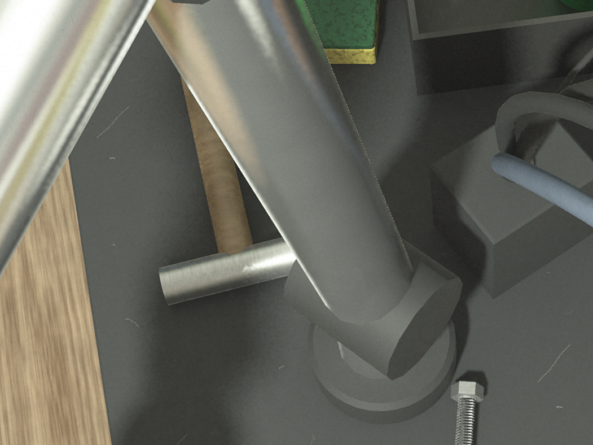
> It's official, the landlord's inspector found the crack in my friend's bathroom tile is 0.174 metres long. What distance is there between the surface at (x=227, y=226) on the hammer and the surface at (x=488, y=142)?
0.196 metres.
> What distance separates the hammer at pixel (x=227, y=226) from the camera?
1.04 metres.
